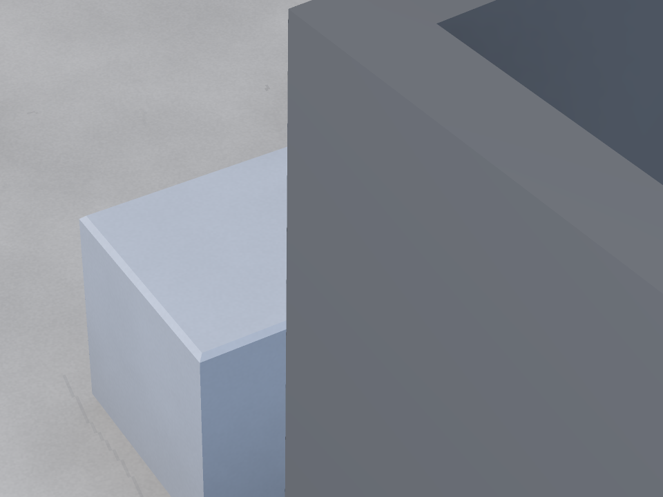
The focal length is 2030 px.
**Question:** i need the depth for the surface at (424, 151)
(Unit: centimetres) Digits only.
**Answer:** 23.9

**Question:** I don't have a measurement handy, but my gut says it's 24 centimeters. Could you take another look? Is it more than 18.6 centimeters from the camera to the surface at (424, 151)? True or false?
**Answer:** true

